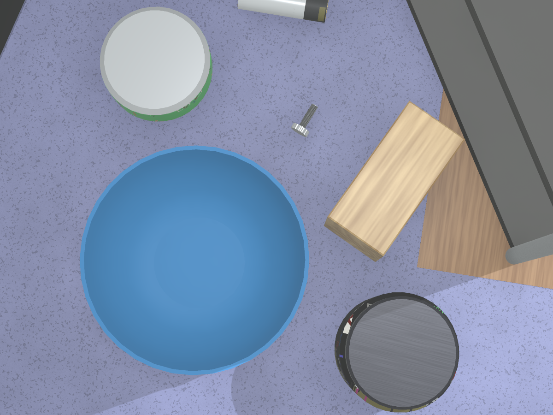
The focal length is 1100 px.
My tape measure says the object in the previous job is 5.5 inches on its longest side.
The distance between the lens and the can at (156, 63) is 33 inches.
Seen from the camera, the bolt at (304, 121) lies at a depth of 33.8 inches.
